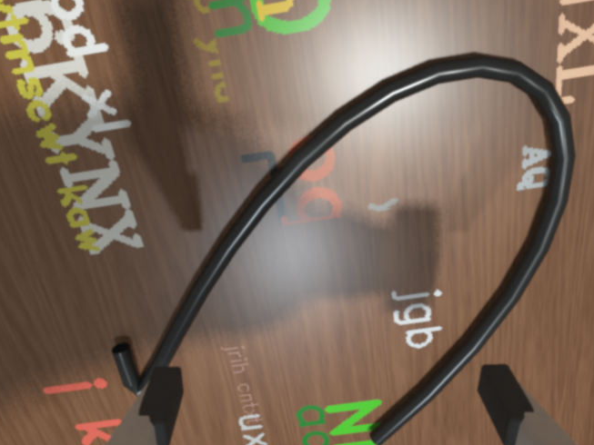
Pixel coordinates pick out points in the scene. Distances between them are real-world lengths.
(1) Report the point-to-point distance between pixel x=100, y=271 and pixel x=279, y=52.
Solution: About 0.09 m apart.
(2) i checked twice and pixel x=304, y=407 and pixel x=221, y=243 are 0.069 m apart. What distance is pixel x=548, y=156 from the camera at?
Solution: 0.137 m from the camera.
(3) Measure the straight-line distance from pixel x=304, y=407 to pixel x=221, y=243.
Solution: It comes to 0.069 m.
